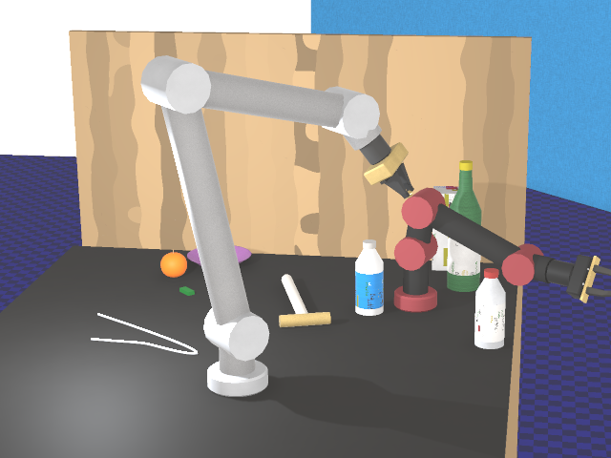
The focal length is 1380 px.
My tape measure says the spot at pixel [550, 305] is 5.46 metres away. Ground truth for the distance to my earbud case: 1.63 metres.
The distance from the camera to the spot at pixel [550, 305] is 5.46 metres.
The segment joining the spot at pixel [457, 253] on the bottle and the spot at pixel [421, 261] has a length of 0.17 metres.
